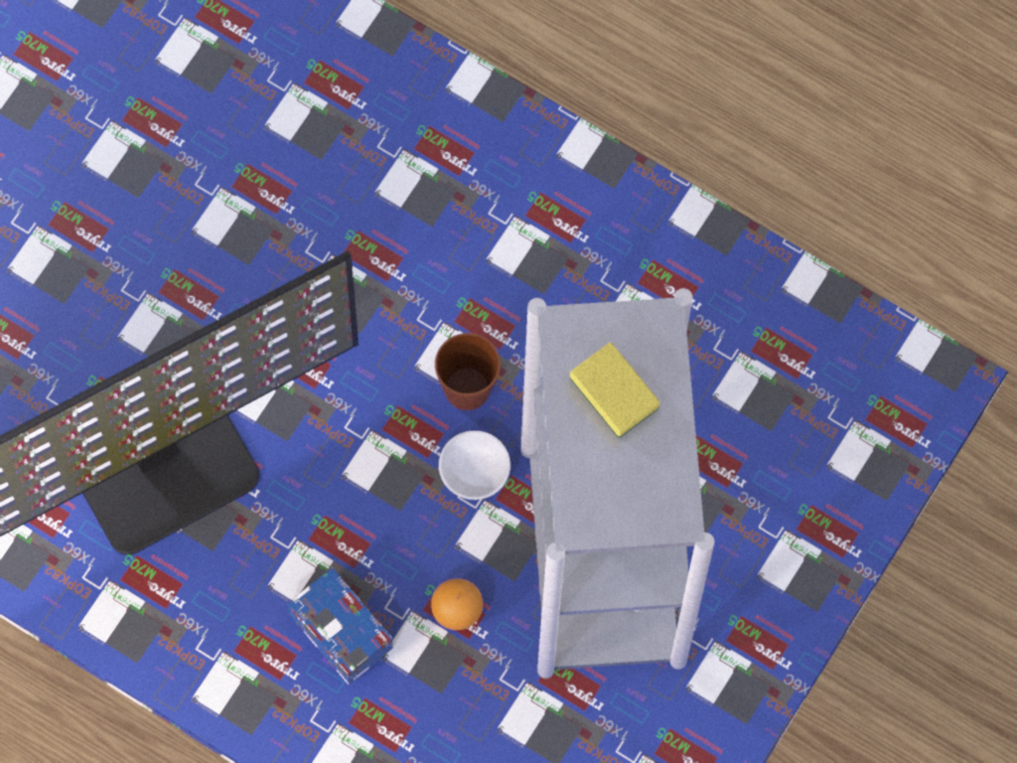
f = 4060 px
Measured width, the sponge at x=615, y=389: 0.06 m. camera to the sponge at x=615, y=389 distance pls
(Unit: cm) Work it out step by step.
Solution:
Real size = 6.0 cm (given)
Edge pixels: (594, 406), (635, 373)
Size in pixels = sqrt((635 - 594)**2 + (406 - 373)**2) = 53 px
Distance from the camera = focal length * real size / size in pixels = 4060 * 6.0 / 53 = 459.6 cm
